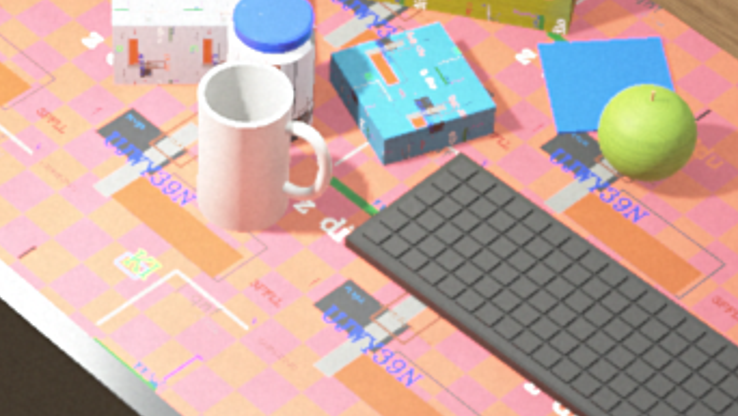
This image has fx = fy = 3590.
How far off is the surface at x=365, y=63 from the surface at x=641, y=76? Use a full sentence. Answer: Going straight from the surface at x=641, y=76 to the surface at x=365, y=63 covers 0.7 feet.
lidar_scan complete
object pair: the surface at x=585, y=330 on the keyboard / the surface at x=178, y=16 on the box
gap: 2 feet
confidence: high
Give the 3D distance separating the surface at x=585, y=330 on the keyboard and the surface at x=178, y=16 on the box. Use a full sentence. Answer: The distance from the surface at x=585, y=330 on the keyboard to the surface at x=178, y=16 on the box is 2 feet.
